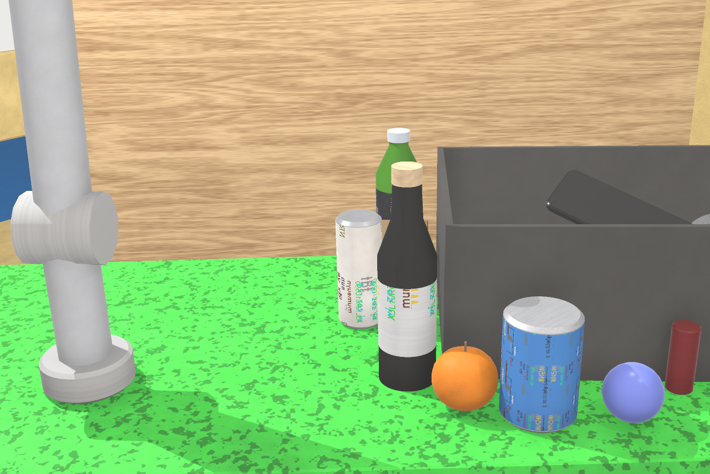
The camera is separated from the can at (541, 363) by 763 millimetres.
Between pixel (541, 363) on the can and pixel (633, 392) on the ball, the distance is 93 millimetres.
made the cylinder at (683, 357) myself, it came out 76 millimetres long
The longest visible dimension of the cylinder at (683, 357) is 76 millimetres.
